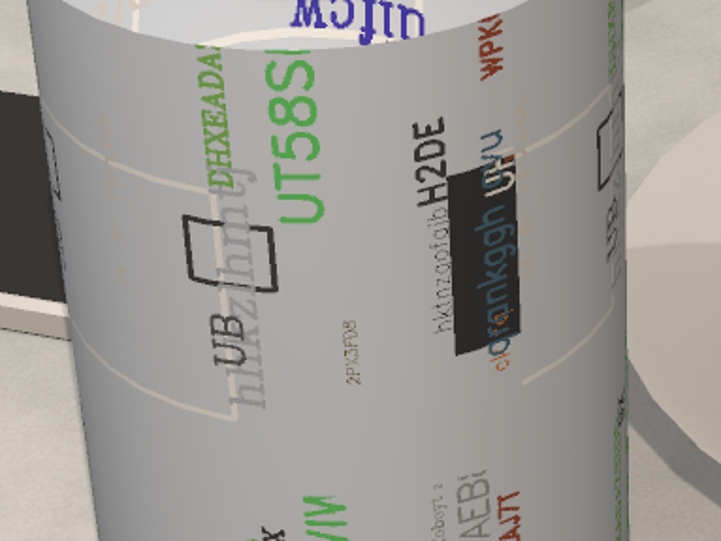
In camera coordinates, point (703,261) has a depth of 53 centimetres.
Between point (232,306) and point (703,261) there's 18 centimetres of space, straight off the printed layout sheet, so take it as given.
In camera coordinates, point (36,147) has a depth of 65 centimetres.
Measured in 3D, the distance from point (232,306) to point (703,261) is 18 centimetres.
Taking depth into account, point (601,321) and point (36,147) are 23 centimetres apart.
